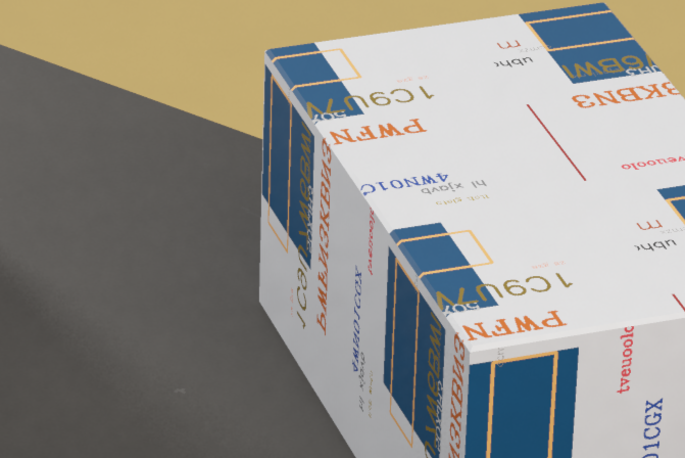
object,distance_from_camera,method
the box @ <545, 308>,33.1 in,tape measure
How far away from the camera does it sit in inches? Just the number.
33.1
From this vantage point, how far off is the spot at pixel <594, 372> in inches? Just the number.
33.1
